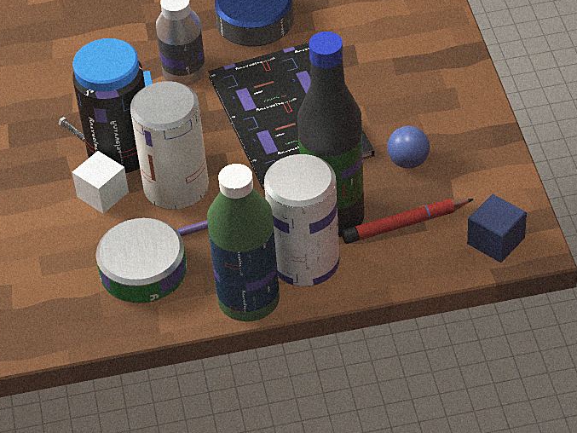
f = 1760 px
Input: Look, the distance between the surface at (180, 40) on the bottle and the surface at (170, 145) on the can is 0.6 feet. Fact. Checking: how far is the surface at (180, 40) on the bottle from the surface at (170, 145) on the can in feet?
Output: 0.6 feet
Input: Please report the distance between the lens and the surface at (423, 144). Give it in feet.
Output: 5.7 feet
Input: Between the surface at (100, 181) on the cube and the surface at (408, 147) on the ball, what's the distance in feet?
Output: 1 foot
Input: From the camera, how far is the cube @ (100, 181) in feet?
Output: 5.7 feet
